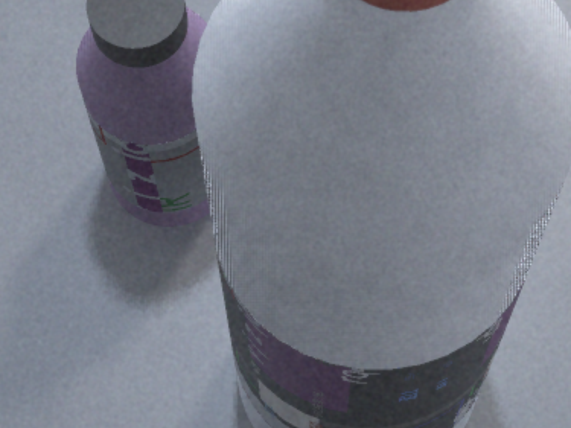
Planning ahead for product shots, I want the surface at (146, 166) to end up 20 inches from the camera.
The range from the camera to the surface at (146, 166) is 21 inches.
